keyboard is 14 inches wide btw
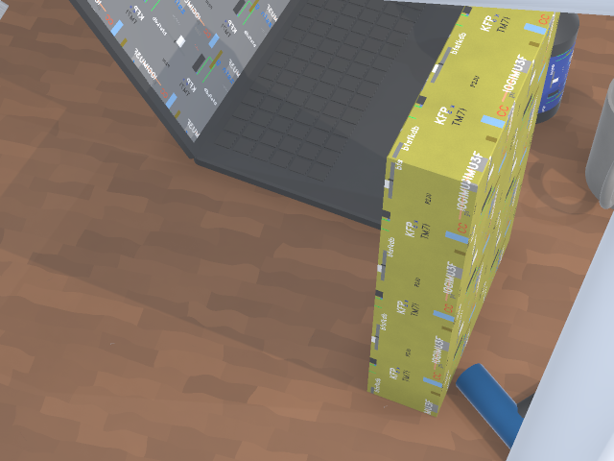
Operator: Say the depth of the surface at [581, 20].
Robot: 49.4 inches
